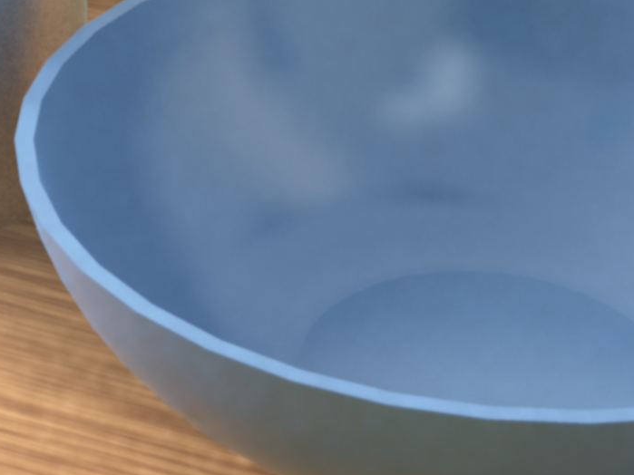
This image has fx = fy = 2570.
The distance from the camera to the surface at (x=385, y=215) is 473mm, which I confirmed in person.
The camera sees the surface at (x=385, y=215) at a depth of 473mm.
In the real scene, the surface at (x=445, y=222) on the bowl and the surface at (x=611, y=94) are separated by 39mm, point to point.
